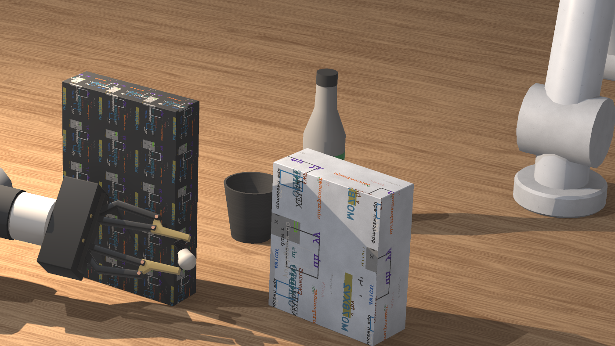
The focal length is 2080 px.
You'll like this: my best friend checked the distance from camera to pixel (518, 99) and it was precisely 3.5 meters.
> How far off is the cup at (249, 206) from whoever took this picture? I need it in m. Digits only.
2.88
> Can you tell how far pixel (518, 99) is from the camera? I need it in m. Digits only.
3.5
